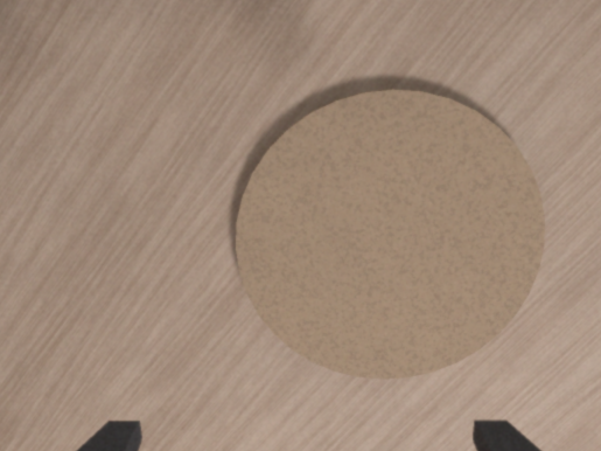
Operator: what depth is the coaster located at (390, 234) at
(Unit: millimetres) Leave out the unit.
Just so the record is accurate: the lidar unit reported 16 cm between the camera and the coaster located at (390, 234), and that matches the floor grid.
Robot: 160
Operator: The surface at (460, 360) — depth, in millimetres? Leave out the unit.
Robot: 173
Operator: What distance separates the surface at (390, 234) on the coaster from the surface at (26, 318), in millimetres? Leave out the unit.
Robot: 128
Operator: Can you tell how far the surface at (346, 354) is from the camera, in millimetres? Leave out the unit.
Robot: 174
